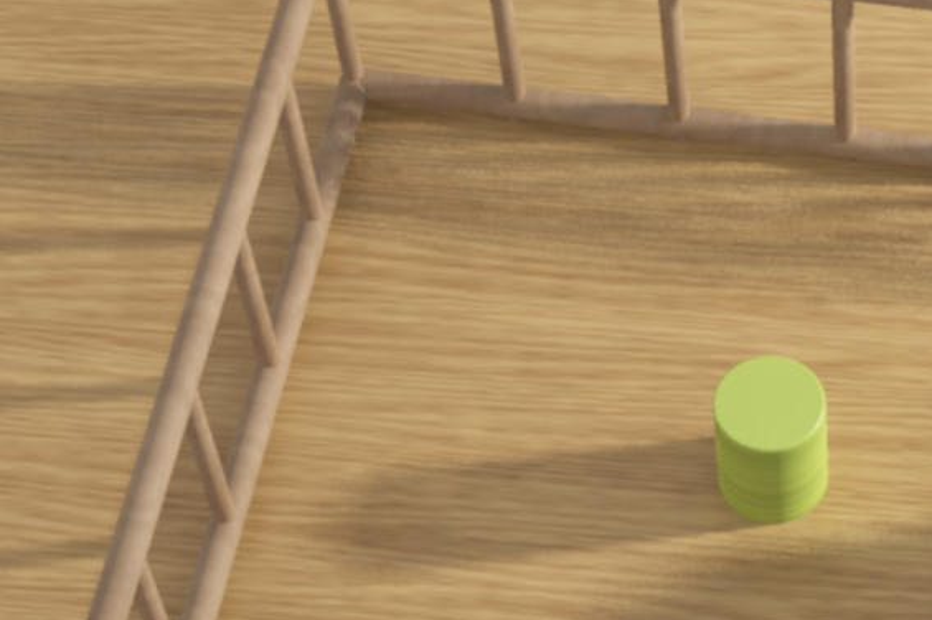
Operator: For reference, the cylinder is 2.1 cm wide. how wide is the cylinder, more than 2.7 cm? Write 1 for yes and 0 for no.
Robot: 0
